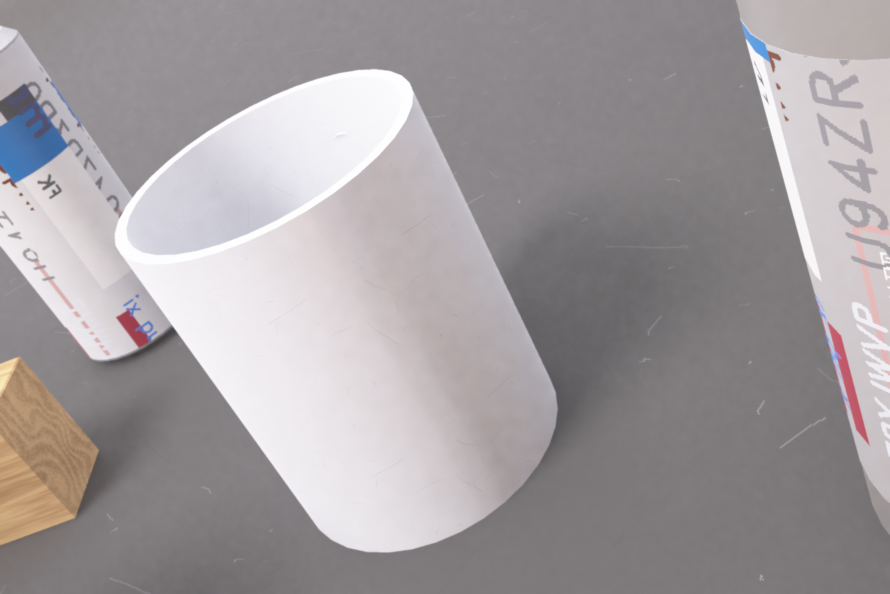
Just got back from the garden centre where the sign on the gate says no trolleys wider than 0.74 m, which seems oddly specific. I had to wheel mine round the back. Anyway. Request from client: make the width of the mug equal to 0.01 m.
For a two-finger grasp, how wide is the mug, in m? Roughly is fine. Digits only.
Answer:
0.08
